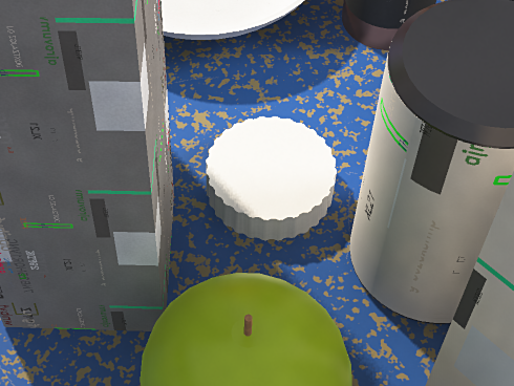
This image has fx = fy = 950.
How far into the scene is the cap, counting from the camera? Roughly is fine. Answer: About 41cm.
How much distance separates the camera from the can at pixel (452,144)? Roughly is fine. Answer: About 29cm.
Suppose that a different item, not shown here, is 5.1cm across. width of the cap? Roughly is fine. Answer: About 6cm.
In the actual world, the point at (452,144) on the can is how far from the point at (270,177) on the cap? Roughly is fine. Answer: About 13cm.
